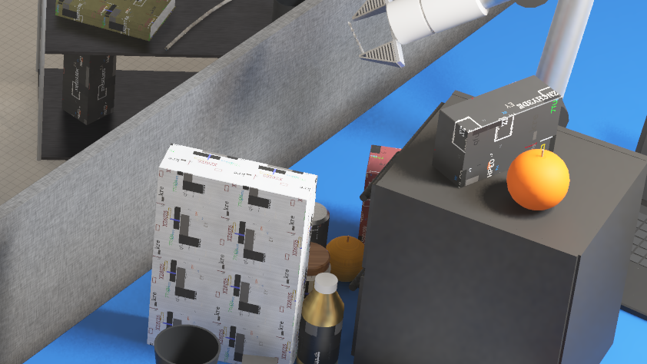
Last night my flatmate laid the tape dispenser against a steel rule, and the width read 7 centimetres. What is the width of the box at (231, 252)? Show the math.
Depth ≈ 376.4 cm
Edges: (153, 251), (306, 268)
Size in the image = √((306 − 153)² + (268 − 251)²) = 154 px
Focal length ≈ 2860 px
Real size = depth × size in the image / focal length = 376.4 × 154 / 2860 = 20.3 cm
